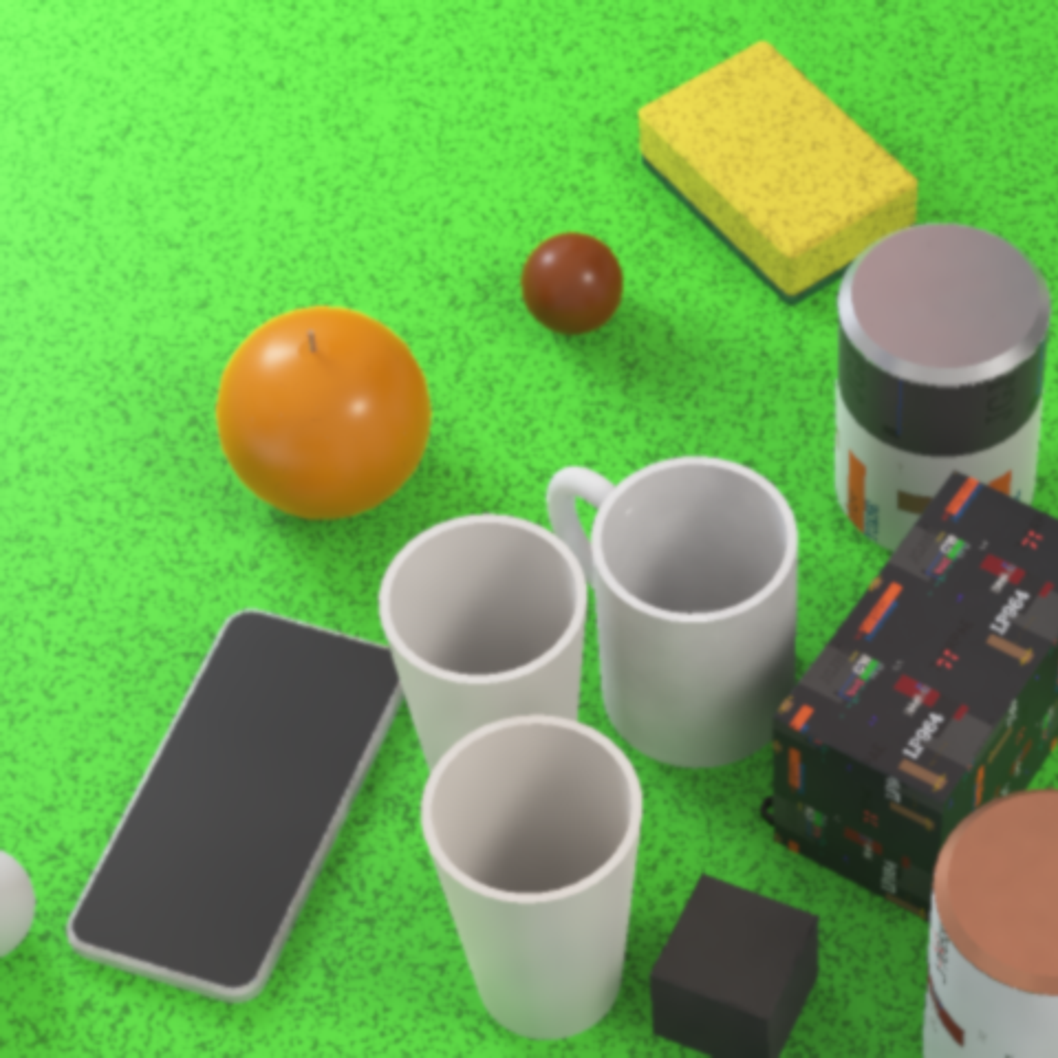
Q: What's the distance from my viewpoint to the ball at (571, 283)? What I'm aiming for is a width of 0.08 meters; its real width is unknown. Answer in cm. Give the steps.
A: True size ≈ 3.9 cm
Edge pixels: (521, 283), (622, 283)
Size in the image = 622 - 521 = 101 px
Focal length ≈ 3540 px
Distance = focal length · true size / size in the image = 3540 · 3.9 / 101 = 136.7 cm
